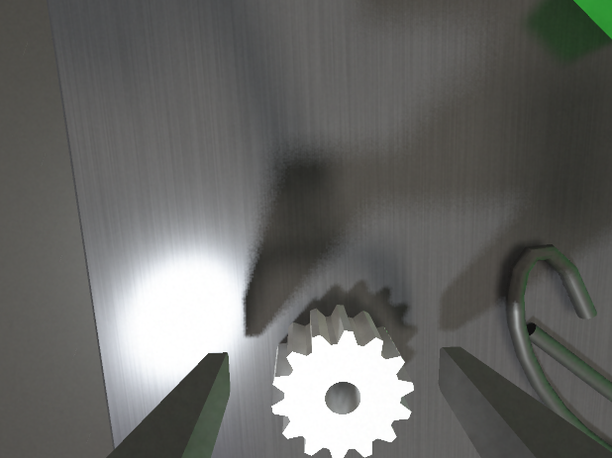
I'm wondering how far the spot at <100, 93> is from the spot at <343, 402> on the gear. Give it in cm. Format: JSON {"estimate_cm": 13.9}
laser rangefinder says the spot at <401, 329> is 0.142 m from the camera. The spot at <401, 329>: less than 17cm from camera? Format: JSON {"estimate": true}
